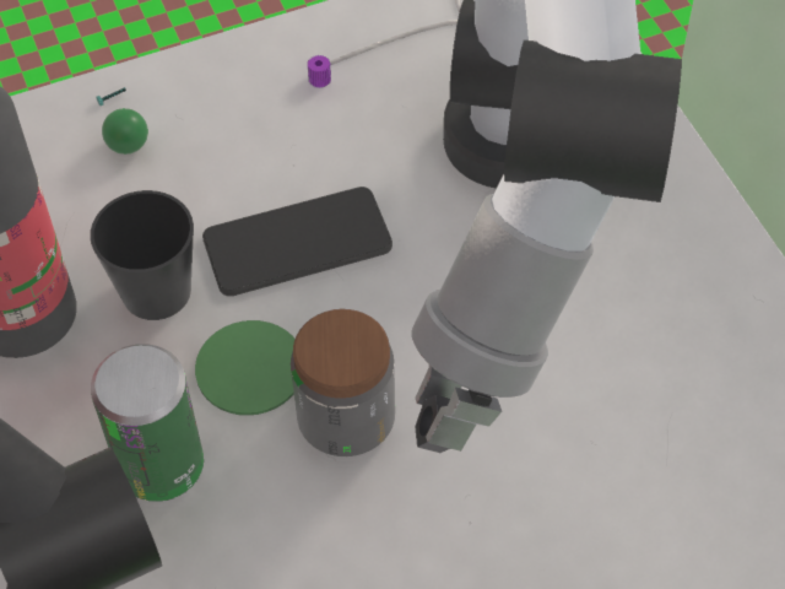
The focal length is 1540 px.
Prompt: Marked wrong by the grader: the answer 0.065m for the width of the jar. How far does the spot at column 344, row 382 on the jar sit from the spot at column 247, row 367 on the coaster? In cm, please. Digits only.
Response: 14.5

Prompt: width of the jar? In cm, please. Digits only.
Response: 7.4

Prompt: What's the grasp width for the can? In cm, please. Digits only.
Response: 6.3

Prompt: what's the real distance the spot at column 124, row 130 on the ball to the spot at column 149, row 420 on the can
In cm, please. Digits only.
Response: 35

